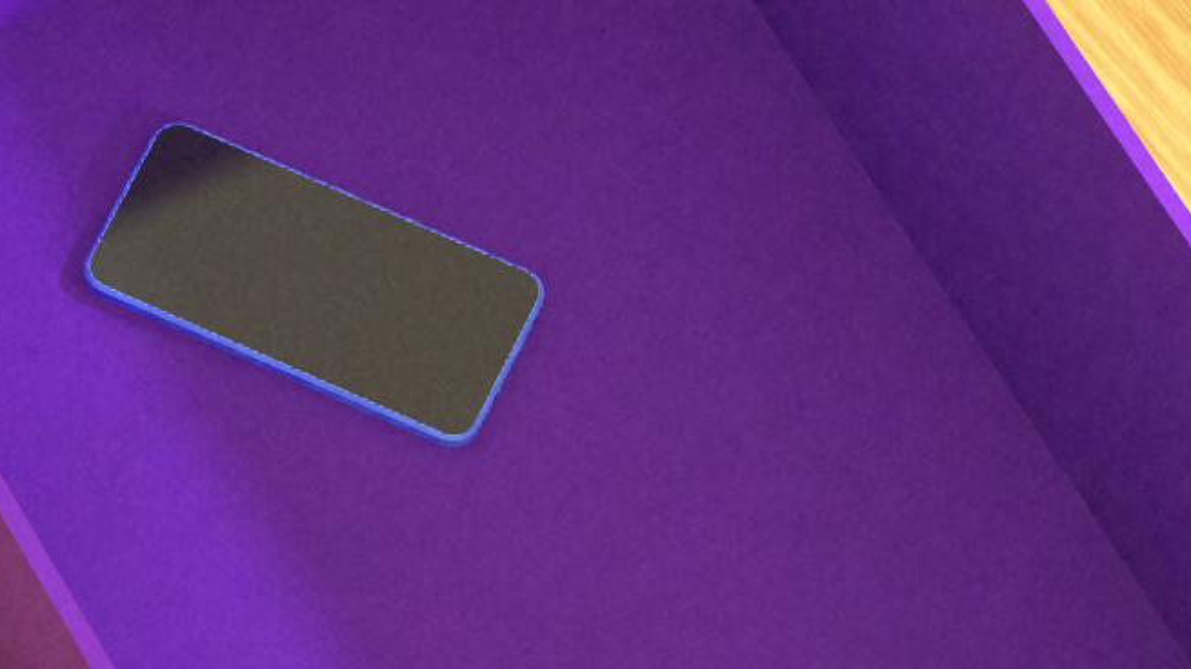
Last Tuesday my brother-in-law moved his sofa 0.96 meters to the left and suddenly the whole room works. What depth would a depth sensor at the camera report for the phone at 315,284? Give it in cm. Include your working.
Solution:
True size ≈ 15.9 cm
Edges: (118, 198), (510, 368)
Size in pixels = √((510 - 118)² + (368 - 198)²) = 427 px
Focal length ≈ 6190 px
Depth = focal length · true size / size in pixels = 6190 · 15.9 / 427 = 230.5 cm
